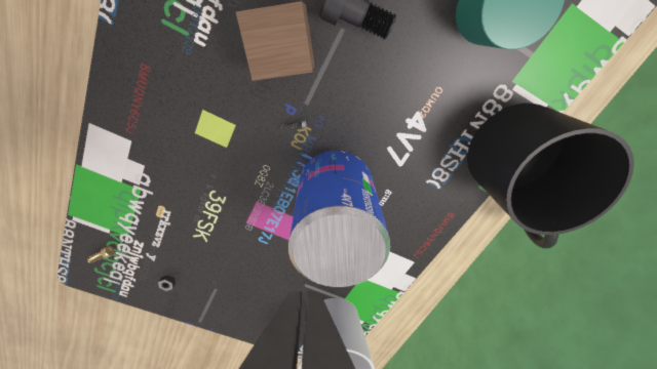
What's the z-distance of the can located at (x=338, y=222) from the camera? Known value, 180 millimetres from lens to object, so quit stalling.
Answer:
180 millimetres
